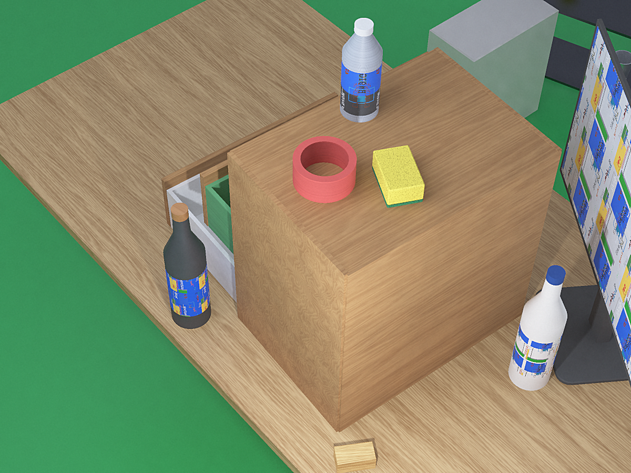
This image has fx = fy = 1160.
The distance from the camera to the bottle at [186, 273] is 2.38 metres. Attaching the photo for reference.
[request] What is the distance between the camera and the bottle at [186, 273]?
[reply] 2.38 metres
